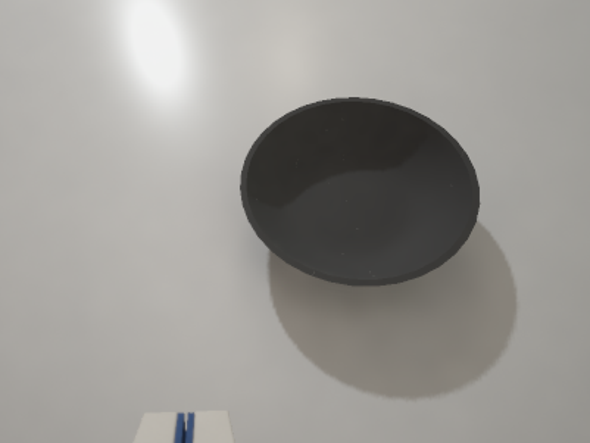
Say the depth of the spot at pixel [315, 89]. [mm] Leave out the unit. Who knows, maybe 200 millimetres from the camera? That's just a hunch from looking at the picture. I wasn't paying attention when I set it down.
255
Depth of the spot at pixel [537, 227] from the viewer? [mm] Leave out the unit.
209
